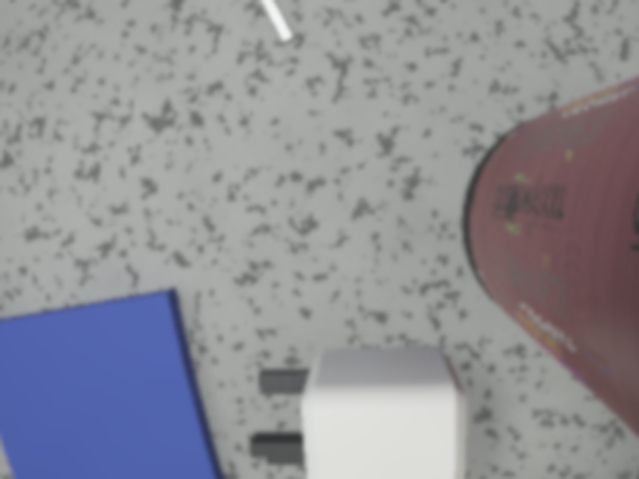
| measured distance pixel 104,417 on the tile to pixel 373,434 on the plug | 8.9 centimeters |
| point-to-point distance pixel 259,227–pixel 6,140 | 9.1 centimeters |
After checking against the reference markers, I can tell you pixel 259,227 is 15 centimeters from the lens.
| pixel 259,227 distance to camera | 15 centimeters |
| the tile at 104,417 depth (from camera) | 15.1 centimeters |
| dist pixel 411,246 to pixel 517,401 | 5.4 centimeters |
